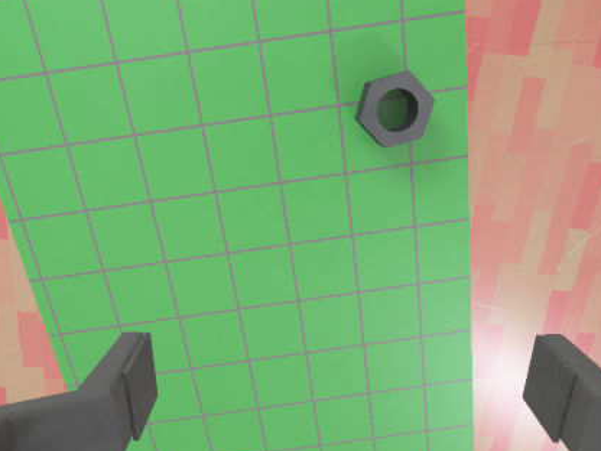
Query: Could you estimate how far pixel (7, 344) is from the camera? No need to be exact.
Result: 0.26 metres.
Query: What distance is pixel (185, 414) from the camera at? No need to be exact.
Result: 0.27 metres.
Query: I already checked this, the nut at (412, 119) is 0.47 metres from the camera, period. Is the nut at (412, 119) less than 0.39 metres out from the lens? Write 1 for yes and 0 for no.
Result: 0
